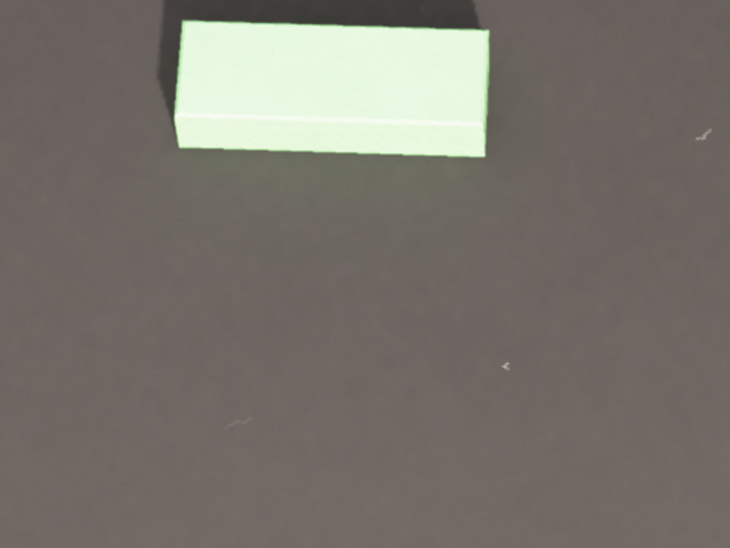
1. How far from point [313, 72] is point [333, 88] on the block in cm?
0.7 centimetres
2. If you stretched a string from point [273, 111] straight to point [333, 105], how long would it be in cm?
1.6 centimetres
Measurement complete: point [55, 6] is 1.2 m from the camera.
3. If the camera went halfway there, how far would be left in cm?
60 centimetres
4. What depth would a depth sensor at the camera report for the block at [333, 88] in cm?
116.5 centimetres
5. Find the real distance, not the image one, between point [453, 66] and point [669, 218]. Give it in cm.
6.9 centimetres
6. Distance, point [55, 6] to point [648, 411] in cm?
19.8 centimetres
